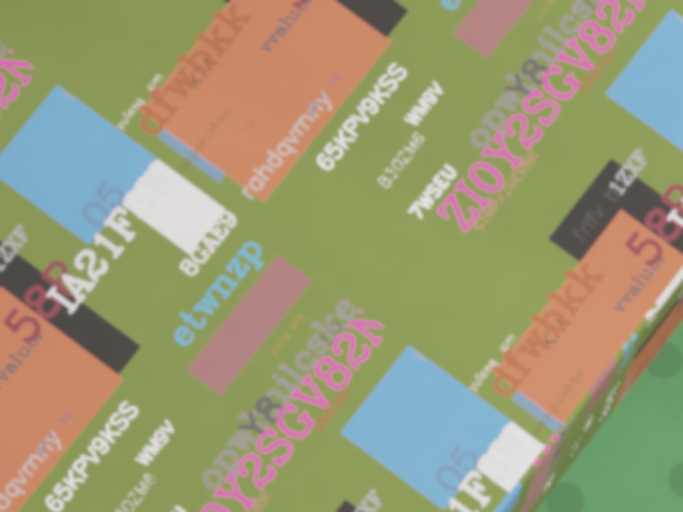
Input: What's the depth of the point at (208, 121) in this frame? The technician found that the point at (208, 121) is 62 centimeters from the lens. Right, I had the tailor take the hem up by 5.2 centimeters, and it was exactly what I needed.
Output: 62 centimeters.
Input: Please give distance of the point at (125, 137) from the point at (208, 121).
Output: 1 centimeter.
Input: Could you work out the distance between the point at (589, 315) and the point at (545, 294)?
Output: 0.6 centimeters.
